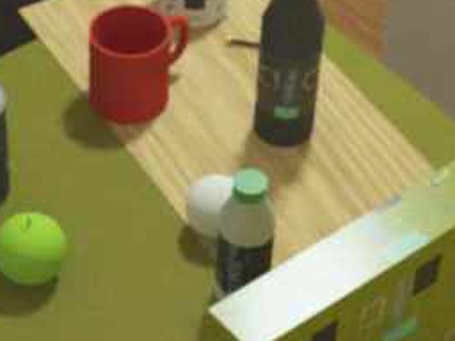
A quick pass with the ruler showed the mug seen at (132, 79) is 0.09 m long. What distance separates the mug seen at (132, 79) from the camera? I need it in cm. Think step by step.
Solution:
Actual size = 9.0 cm, as given
Edge pixels: (115, 123), (145, 8)
Size in the image = sqrt((145 - 115)^2 + (123 - 8)^2) = 119 px
Focal length: about 1810 px
Depth = focal length * actual size / size in the image = 1810 * 9.0 / 119 = 136.9 cm
